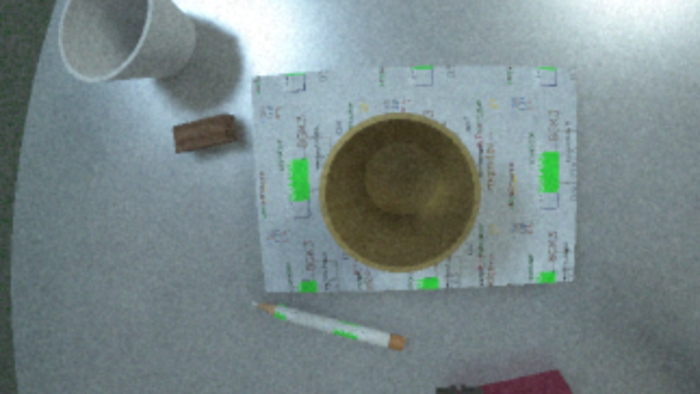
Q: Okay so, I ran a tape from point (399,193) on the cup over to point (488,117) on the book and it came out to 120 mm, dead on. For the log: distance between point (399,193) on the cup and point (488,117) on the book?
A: 120 mm
